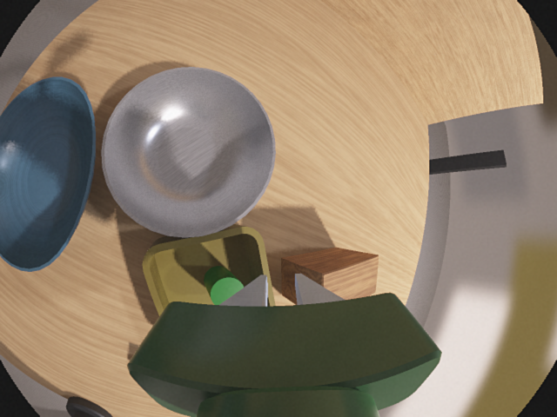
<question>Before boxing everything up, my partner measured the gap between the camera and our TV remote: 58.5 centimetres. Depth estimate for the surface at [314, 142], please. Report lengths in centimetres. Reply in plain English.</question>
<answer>The distance between the lens and the surface at [314, 142] is 28.6 centimetres.</answer>
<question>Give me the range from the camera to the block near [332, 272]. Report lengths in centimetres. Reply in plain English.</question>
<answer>Relative to the camera, the block near [332, 272] sits at a depth of 18.8 centimetres.</answer>
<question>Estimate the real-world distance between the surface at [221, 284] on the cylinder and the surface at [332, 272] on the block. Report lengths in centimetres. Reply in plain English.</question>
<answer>As the crow flies, the surface at [221, 284] on the cylinder to the surface at [332, 272] on the block is 11 centimetres.</answer>
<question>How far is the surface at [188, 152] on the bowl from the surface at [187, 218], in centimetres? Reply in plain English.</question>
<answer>From the surface at [188, 152] on the bowl to the surface at [187, 218] it is 7.6 centimetres.</answer>
